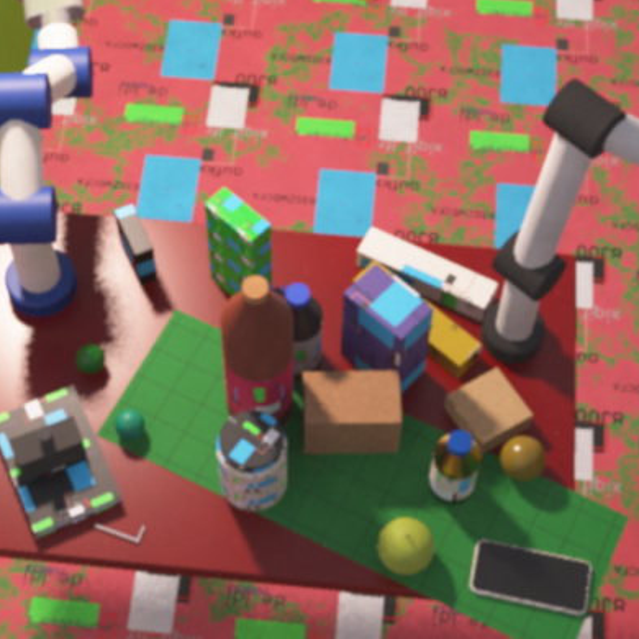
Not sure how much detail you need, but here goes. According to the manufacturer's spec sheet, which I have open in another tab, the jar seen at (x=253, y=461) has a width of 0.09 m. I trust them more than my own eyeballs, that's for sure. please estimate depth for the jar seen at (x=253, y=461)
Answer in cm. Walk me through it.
Physical span ≈ 9.0 cm (as stated)
Opposite edges: (218, 460), (285, 460)
Span in the image = 285 - 218 = 67 px
Focal length ≈ 1600 px
Depth = focal length · physical span / span in the image = 1600 · 9.0 / 67 = 214.9 cm
